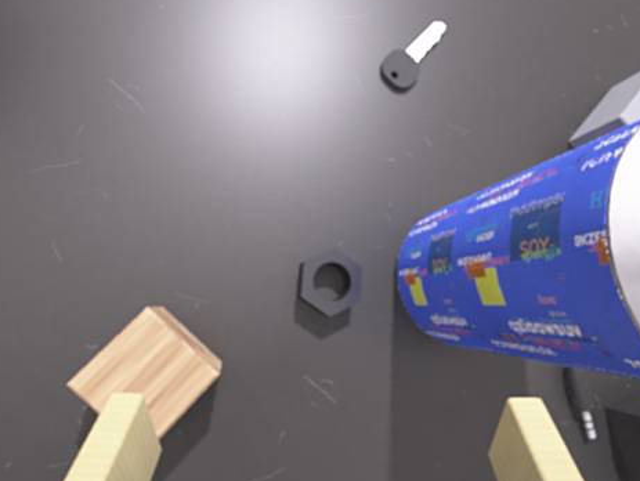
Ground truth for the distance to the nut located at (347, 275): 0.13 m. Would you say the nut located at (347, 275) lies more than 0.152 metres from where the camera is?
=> No.
